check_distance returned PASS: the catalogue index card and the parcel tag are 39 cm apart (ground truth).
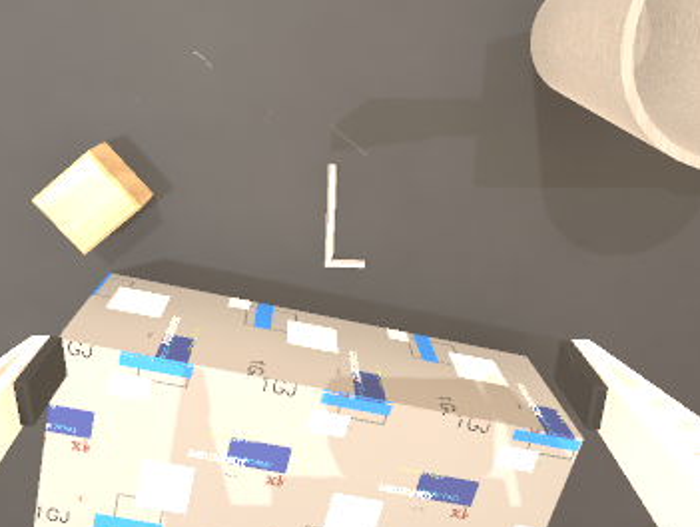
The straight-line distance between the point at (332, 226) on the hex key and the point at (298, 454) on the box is 9 cm.
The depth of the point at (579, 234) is 26 cm.
